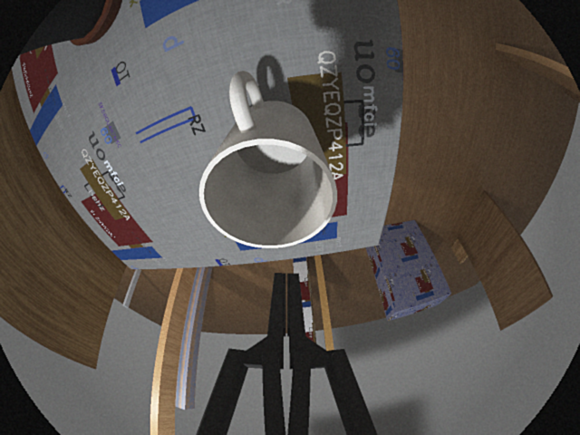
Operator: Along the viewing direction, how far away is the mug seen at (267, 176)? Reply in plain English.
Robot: The z-distance from the camera to the mug seen at (267, 176) is 8.9 in.
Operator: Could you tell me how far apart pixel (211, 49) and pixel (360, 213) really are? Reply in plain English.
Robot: From pixel (211, 49) to pixel (360, 213) it is 11.3 in.
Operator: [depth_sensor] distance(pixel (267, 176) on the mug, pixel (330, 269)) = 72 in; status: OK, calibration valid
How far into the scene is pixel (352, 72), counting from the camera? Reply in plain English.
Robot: The distance from the camera to pixel (352, 72) is 5.9 in.
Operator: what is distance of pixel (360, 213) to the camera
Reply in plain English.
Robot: Relative to the camera, pixel (360, 213) sits at a depth of 11.3 in.
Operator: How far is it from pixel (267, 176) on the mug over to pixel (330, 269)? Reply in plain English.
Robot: The segment joining pixel (267, 176) on the mug and pixel (330, 269) has a length of 72 in.
